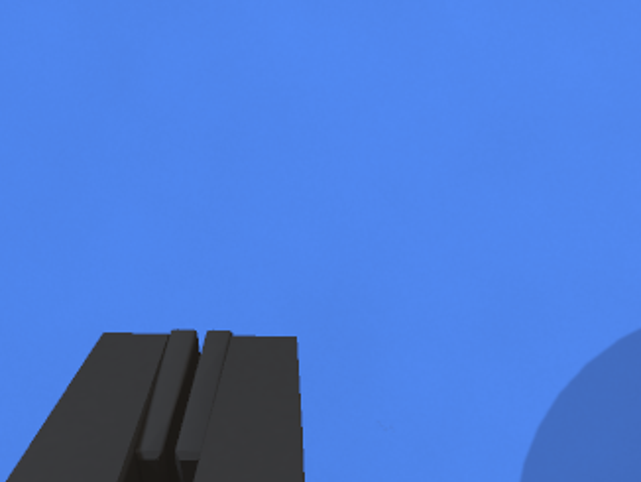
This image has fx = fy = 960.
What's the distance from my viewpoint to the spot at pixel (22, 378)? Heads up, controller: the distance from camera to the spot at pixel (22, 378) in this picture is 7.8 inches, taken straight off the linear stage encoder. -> The camera is 7.8 inches from the spot at pixel (22, 378).
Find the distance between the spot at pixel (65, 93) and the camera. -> It's 7.3 inches away.
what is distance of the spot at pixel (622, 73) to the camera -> The camera is 6.3 inches from the spot at pixel (622, 73).
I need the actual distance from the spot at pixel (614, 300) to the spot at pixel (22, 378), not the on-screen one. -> It comes to 4.6 inches.
